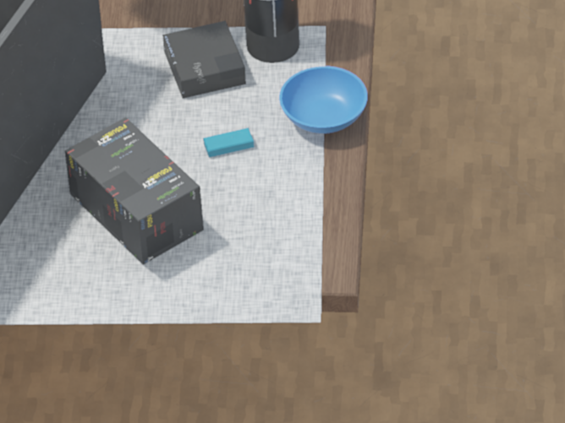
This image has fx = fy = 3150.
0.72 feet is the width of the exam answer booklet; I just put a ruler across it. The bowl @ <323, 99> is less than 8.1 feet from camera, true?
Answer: No.
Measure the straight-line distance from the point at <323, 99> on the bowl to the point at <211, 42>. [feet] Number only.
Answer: 0.5
